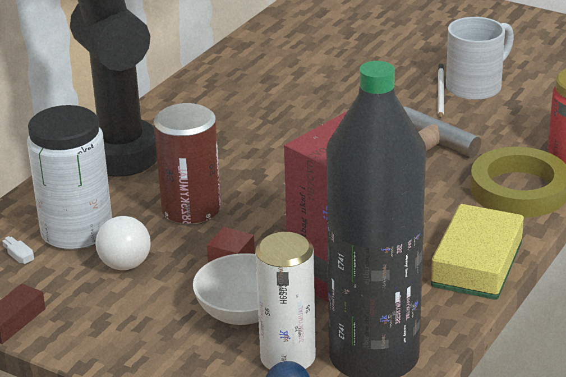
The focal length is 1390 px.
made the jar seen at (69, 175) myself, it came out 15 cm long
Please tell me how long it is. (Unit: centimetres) 15 cm.
